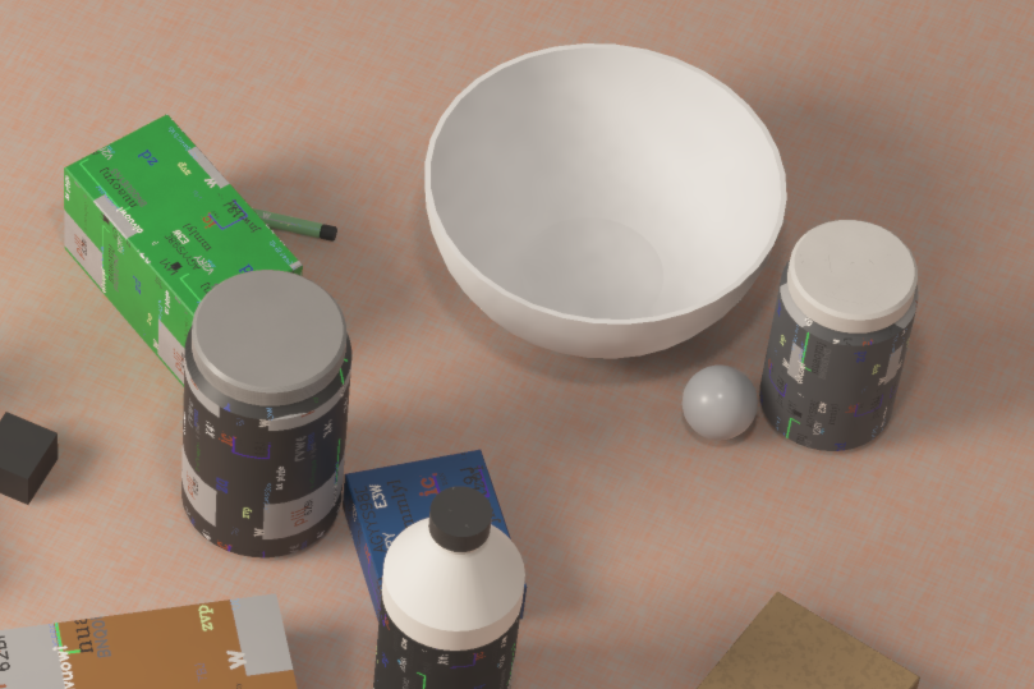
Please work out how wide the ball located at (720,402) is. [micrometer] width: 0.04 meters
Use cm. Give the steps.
Actual span = 4.0 cm (your figure)
So the width is 4.0 cm.
